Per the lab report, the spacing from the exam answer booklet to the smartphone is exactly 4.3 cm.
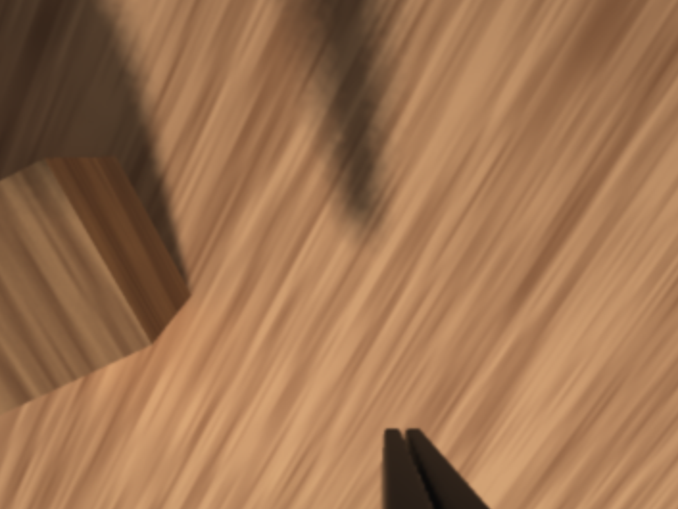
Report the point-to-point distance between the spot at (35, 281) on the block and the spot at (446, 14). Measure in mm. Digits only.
107
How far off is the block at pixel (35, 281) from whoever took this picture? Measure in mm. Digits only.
102
